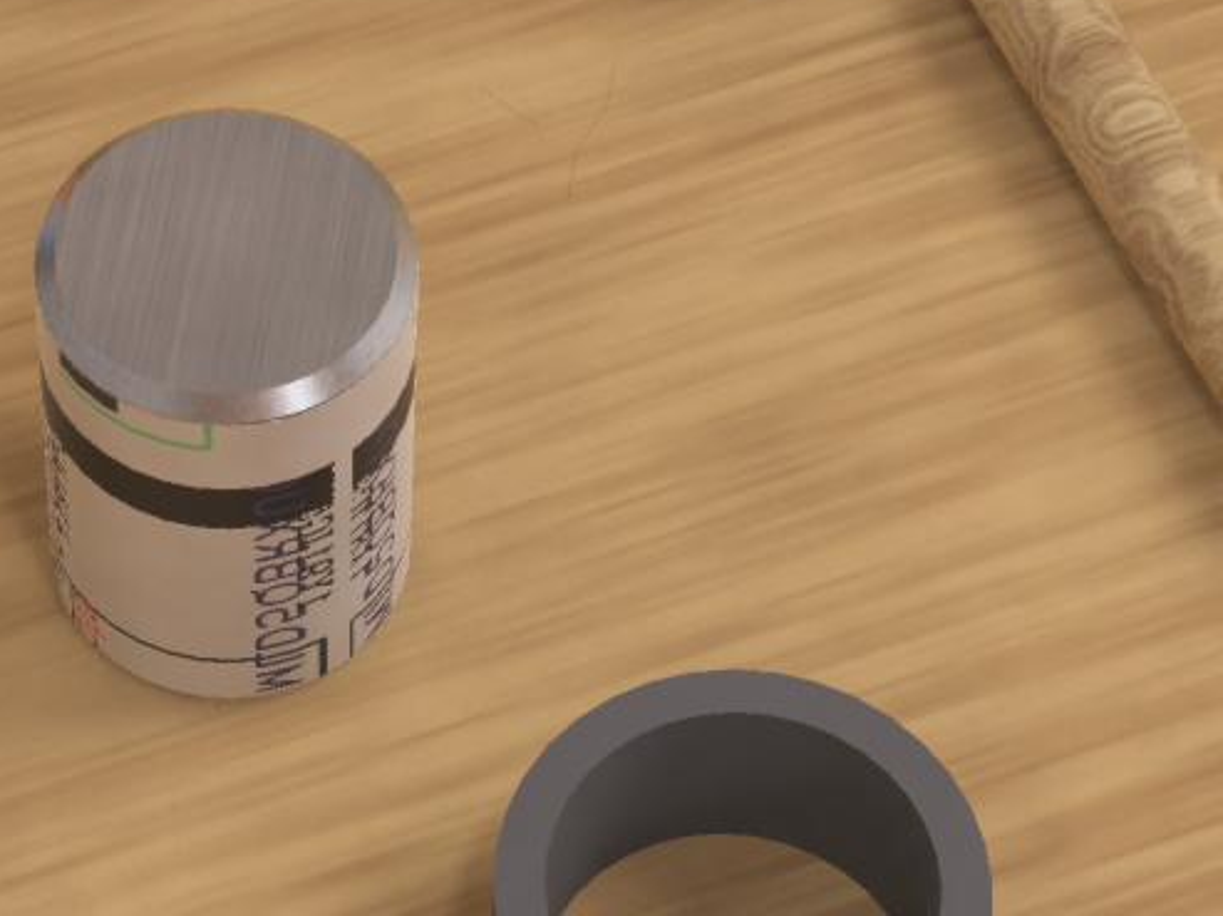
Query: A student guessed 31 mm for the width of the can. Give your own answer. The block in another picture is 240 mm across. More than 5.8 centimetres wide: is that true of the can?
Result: Yes.
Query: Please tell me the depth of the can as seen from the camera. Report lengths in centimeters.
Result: 113 centimetres.
